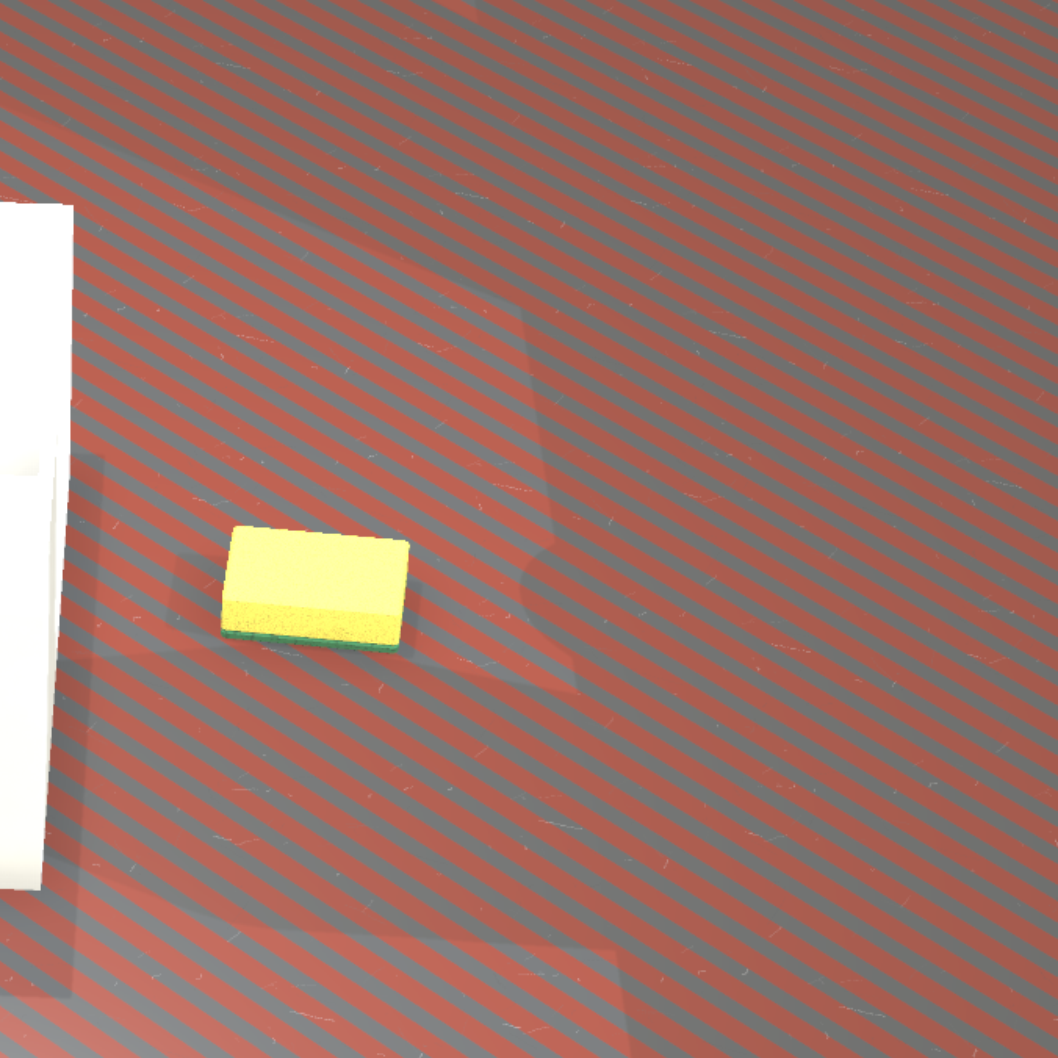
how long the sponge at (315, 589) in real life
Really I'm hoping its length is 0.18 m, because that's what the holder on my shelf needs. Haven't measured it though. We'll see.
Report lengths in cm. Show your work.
Depth ≈ 329.4 cm
Endpoints: (225, 581), (404, 597)
Size in pixels = √((404 − 225)² + (597 − 581)²) = 180 px
Focal length ≈ 5180 px
Actual size = depth × size in pixels / focal length = 329.4 × 180 / 5180 = 11.4 cm
